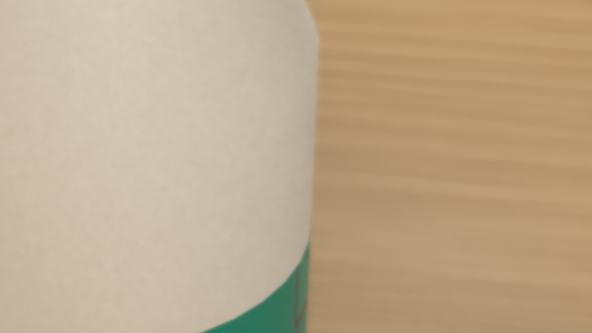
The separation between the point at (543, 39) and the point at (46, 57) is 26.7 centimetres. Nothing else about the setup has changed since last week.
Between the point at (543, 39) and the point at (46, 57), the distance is 26.7 centimetres.
